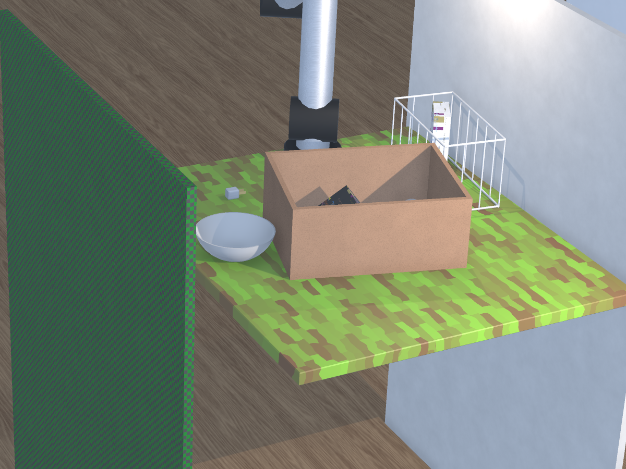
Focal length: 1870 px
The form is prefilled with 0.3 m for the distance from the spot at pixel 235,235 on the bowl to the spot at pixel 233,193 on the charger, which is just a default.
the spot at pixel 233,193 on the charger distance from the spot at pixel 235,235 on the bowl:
0.2 m
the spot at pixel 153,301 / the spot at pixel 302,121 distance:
1 m
